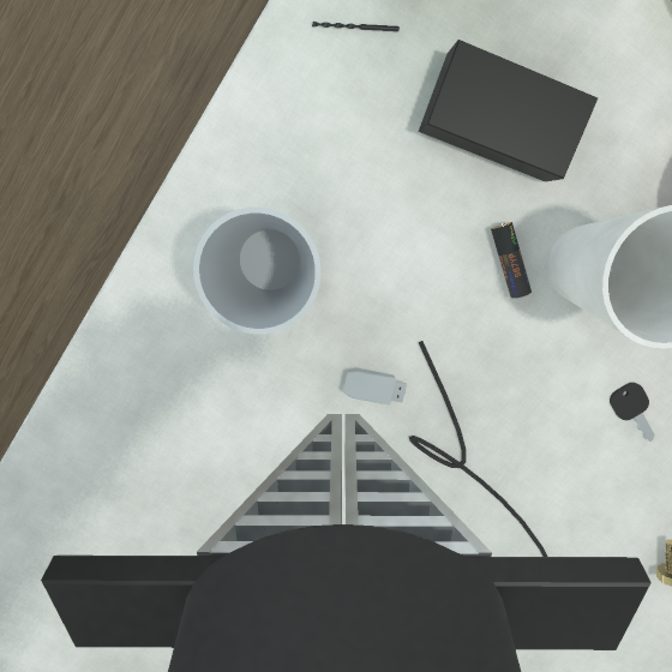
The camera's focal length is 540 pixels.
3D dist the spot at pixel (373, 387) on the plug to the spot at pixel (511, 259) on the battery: 12.7 centimetres
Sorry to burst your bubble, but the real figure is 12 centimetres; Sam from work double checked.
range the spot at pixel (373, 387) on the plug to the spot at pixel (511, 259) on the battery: 12 centimetres
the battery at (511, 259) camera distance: 34 centimetres
